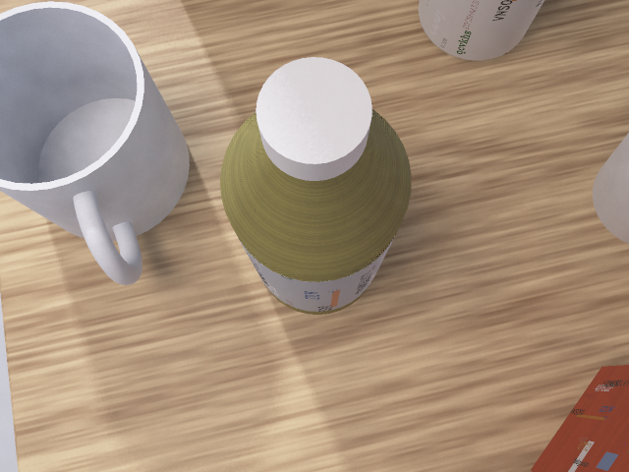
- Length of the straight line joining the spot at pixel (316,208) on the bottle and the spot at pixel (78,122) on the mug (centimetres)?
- Approx. 22.1 cm.
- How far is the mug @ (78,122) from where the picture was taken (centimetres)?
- Approx. 34.2 cm.
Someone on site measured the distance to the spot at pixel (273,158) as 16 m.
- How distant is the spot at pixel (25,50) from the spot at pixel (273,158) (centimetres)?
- Approx. 18.9 cm.
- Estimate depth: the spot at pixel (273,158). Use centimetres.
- 16 m can't be right. It looks like about 16 cm.
